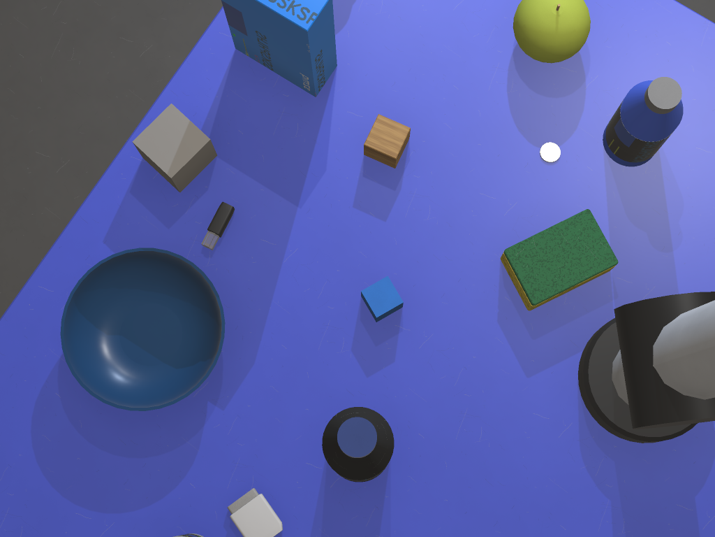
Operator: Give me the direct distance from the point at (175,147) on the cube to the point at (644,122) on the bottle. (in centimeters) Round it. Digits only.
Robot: 44
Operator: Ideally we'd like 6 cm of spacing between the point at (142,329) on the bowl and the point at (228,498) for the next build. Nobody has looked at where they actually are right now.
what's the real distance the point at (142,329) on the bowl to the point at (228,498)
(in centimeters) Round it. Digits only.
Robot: 18
